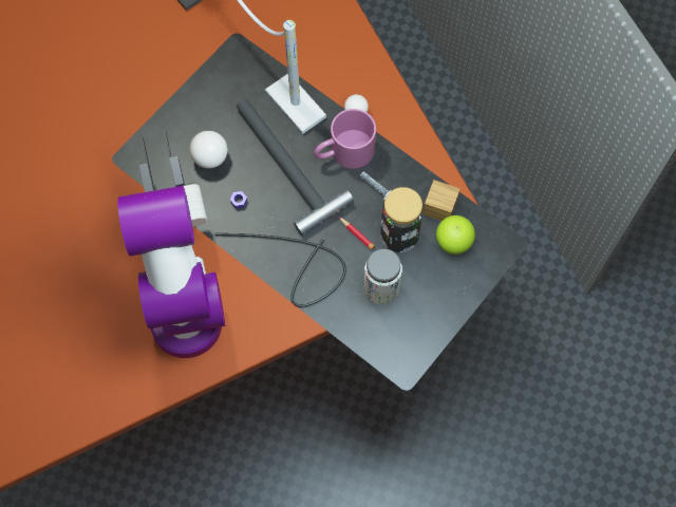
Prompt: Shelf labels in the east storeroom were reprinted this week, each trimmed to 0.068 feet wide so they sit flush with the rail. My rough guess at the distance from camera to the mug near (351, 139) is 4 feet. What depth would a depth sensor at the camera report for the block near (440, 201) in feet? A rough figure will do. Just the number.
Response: 6

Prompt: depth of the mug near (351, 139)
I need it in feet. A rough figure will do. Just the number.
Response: 7

